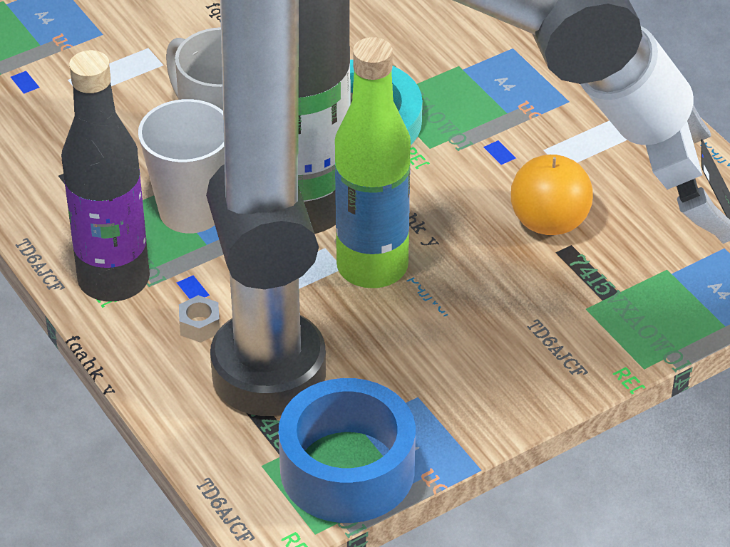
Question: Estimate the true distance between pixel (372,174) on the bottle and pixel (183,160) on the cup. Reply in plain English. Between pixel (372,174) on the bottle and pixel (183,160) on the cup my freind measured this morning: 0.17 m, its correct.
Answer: 0.17 m

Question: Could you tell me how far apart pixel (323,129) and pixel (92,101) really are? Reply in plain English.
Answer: 0.21 m

